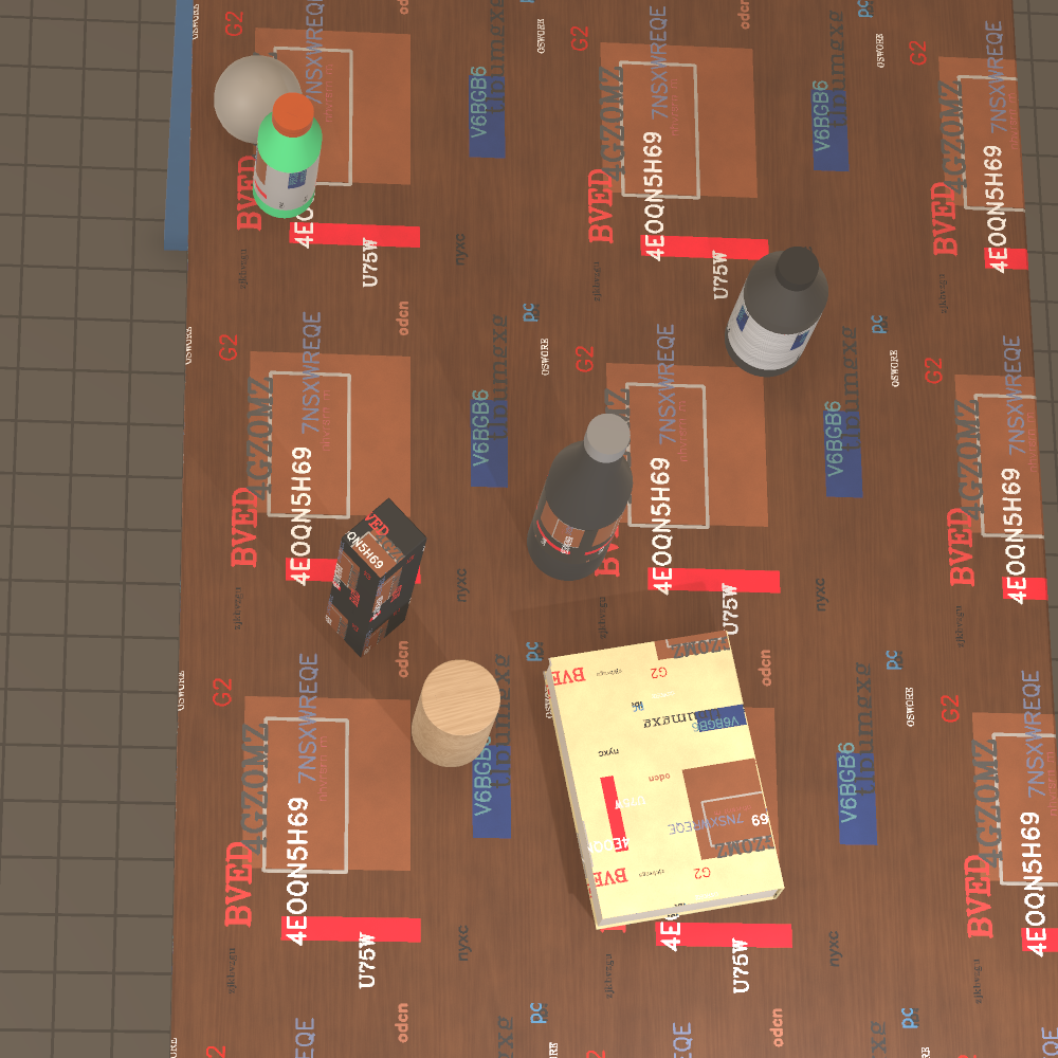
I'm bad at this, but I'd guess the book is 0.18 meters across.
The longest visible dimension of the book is 0.2 meters.
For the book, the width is 0.14 meters.
